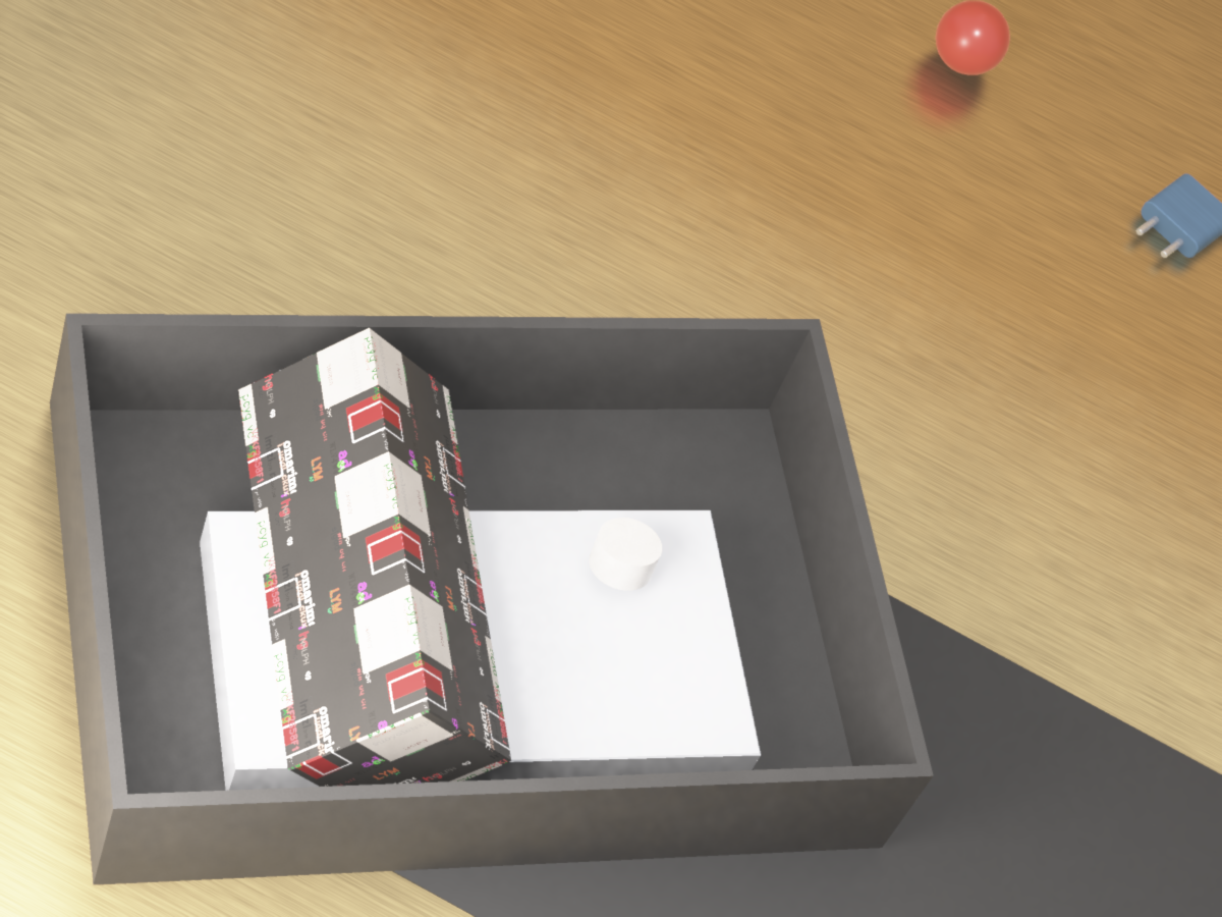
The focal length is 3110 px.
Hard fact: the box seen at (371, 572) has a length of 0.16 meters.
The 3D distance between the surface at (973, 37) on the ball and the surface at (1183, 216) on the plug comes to 0.12 meters.
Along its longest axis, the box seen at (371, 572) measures 0.16 meters.
